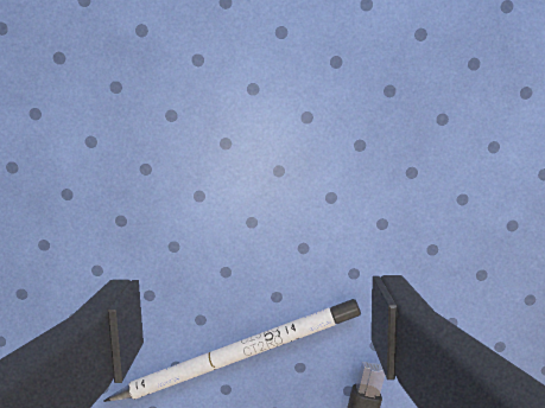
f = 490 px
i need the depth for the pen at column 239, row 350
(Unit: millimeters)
260 millimetres.
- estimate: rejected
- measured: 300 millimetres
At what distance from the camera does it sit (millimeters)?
300 millimetres.
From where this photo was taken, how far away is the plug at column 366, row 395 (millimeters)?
302 millimetres.
